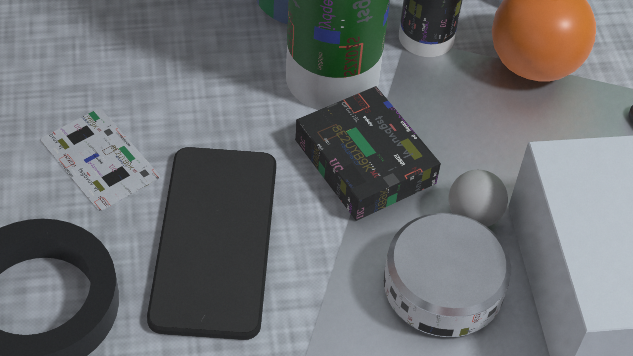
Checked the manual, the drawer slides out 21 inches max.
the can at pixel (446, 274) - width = 3.3 inches
